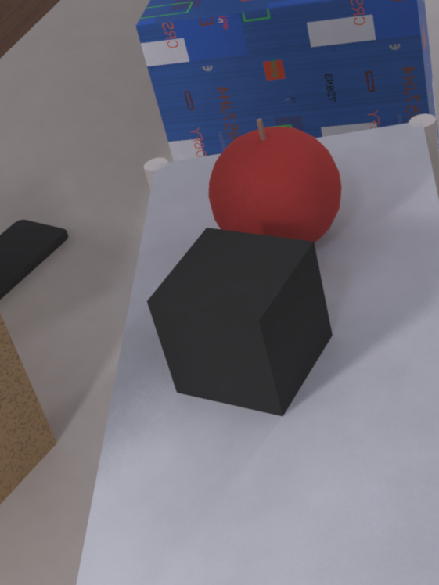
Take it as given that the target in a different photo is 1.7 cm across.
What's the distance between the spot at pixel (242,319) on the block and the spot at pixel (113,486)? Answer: The vector from the spot at pixel (242,319) on the block to the spot at pixel (113,486) has a length of 9 cm.
